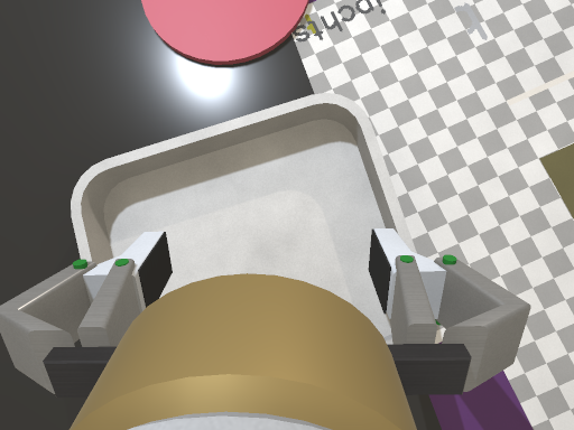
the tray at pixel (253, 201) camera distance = 7.7 inches
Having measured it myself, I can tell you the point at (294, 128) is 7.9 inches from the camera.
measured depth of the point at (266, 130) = 7.7 inches
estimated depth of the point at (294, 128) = 7.9 inches
